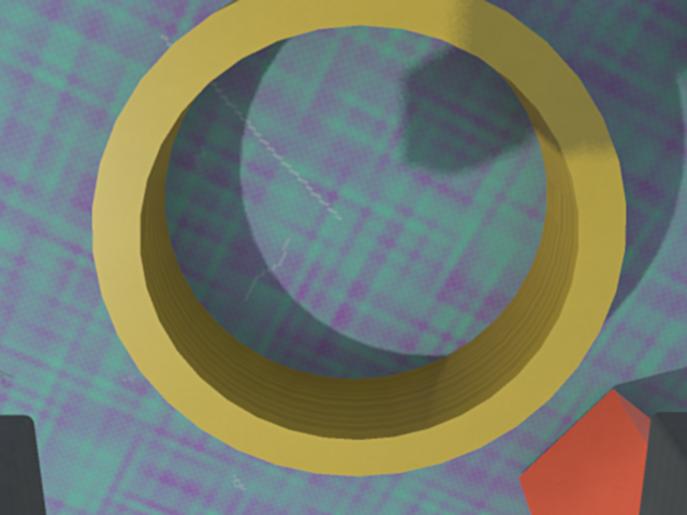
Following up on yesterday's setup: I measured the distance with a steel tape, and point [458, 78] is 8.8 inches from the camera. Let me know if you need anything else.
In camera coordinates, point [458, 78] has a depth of 8.8 inches.
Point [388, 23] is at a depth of 7.3 inches.
